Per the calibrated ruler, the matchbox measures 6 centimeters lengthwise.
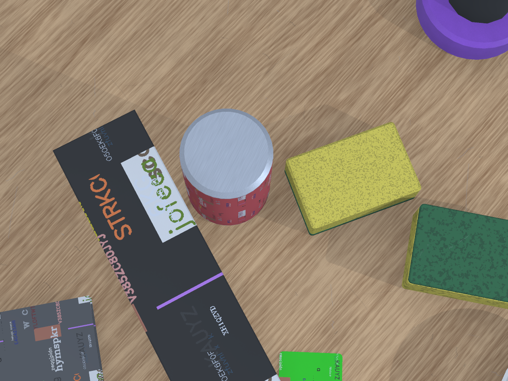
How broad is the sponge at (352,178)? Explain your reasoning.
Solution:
Distance from the camera ≈ 82.3 cm
Endpoints: (338, 140), (366, 215)
Span in the image = √((366 − 338)² + (215 − 140)²) = 80 px
Focal length ≈ 950 px
Actual span = distance from the camera × span in the image / focal length = 82.3 × 80 / 950 = 6.9 cm
